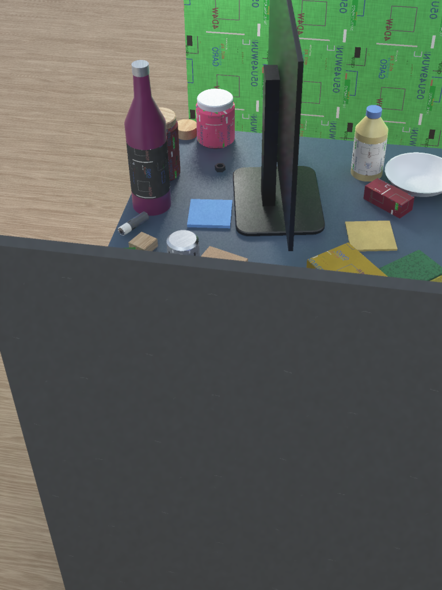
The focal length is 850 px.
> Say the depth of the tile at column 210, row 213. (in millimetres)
about 1641 mm
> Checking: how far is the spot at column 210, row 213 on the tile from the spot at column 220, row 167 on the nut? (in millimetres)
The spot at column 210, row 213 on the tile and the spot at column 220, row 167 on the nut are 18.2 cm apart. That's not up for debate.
182 mm
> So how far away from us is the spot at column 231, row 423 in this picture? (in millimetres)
about 1284 mm
